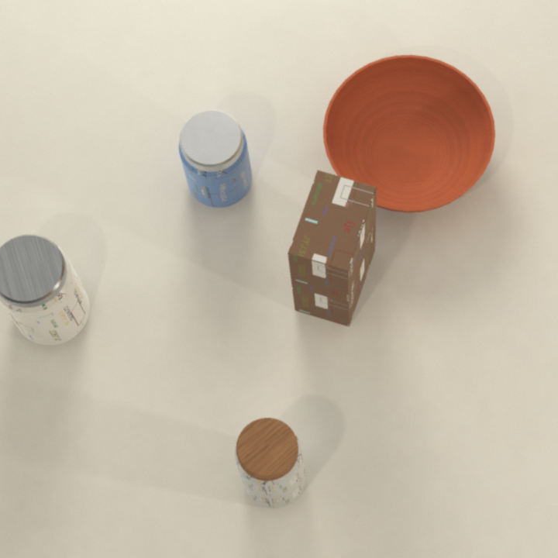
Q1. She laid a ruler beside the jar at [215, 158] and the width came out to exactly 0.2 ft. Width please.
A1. 0.2 ft

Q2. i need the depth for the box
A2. That's 4.2 ft.

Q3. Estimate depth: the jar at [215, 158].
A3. The depth is 4.5 ft.

